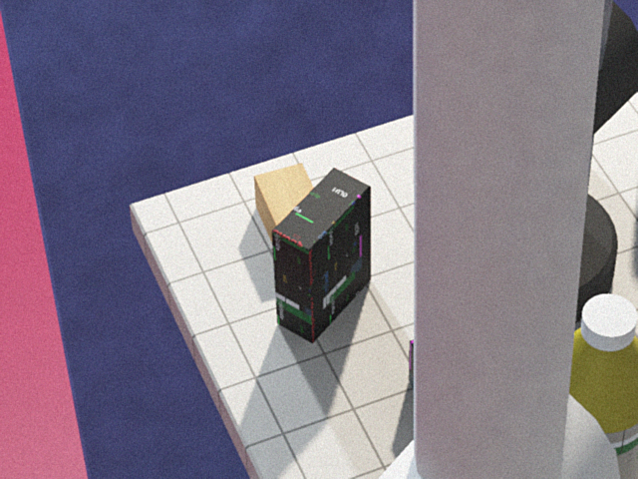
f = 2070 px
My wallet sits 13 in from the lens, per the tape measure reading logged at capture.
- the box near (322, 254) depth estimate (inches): 51
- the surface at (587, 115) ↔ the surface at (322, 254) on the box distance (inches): 16.9
